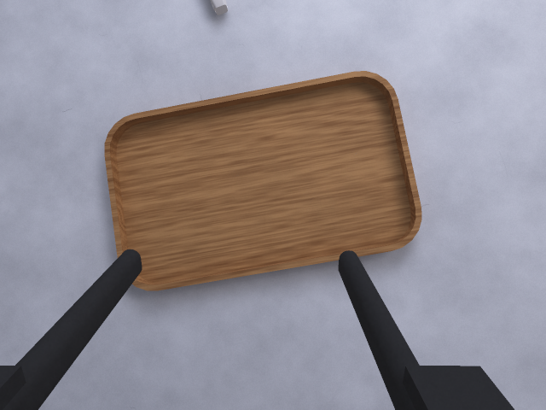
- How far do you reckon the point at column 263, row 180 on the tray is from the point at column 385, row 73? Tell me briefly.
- About 5.3 inches.
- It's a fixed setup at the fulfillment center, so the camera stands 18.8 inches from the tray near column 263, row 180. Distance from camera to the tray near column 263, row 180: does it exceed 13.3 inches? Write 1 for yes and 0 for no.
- 1
